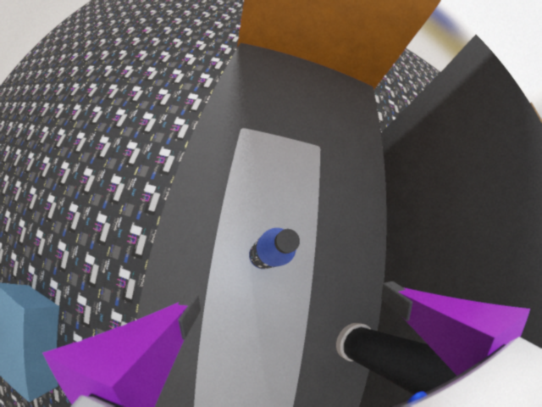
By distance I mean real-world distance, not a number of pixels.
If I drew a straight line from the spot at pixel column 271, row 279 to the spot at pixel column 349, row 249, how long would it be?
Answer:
194 mm.
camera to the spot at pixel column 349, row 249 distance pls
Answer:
483 mm.
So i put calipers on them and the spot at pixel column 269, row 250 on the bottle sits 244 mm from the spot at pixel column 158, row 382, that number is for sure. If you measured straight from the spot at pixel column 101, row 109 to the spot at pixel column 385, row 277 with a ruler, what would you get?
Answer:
2298 mm.
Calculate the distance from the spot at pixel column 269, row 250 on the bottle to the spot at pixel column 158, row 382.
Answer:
244 mm.
